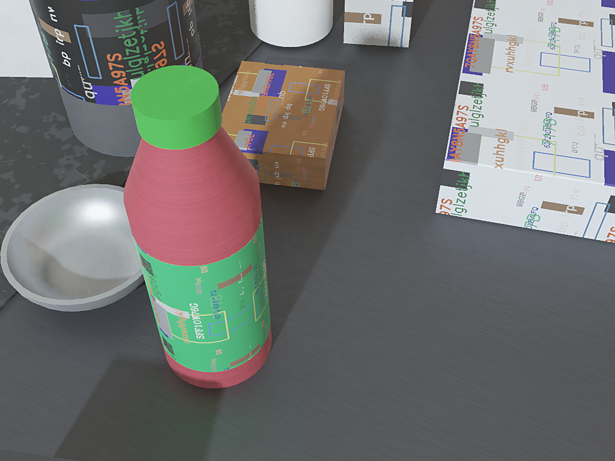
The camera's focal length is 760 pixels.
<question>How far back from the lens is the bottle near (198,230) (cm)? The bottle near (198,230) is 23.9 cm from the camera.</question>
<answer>That's 23.9 cm.</answer>
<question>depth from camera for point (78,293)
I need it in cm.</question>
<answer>The camera is 33.5 cm from point (78,293).</answer>
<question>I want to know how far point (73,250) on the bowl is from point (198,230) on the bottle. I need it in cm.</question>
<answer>It comes to 13.5 cm.</answer>
